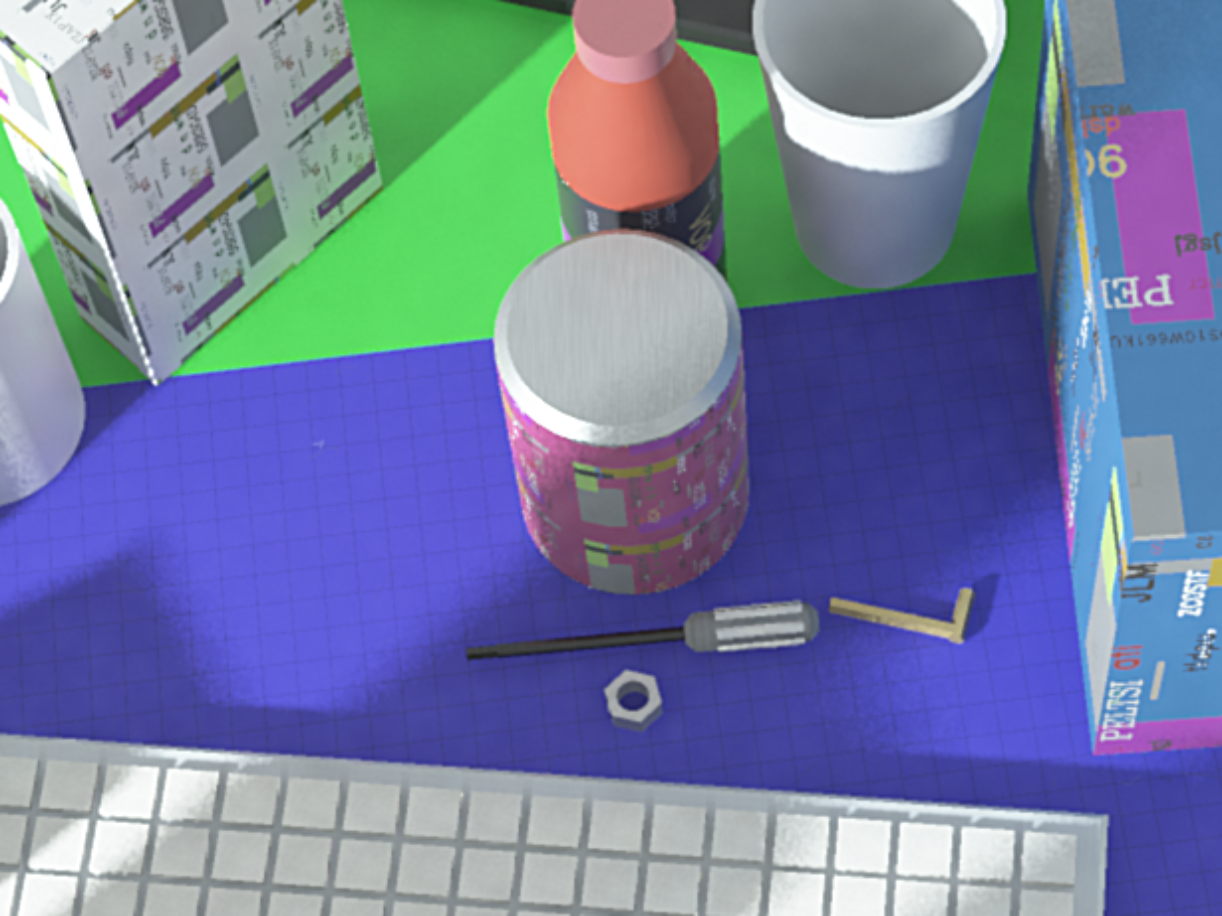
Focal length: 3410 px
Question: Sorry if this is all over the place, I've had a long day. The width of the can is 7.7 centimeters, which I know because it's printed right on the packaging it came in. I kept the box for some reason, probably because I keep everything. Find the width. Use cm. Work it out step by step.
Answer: Real size ~ 7.7 cm (from the question)
There's nothing to calculate: the width is 7.7 cm.
